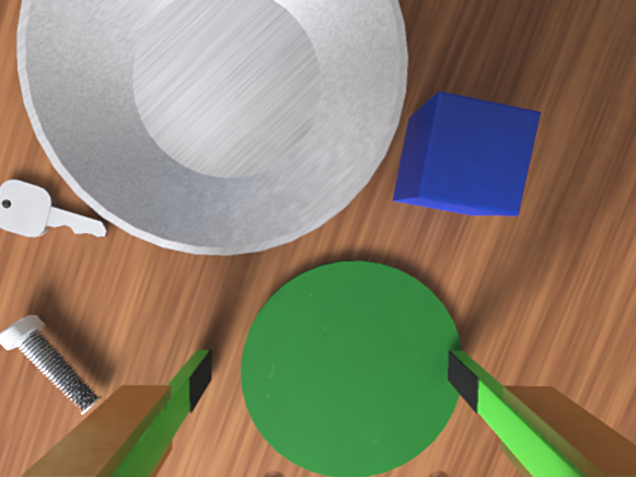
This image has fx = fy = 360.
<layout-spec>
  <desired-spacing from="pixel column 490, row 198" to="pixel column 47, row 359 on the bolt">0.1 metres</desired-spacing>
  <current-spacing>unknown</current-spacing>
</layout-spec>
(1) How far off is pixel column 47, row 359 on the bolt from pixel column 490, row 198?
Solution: approximately 0.191 metres
